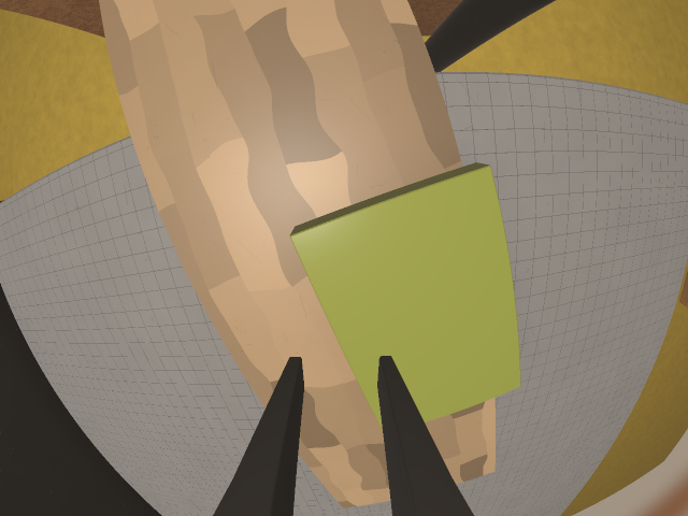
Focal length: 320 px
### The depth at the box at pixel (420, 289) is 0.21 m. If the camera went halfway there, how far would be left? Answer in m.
0.105

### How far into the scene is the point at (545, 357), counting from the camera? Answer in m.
0.27

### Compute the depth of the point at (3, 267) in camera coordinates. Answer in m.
0.234

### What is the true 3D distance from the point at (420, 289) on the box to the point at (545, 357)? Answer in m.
0.184

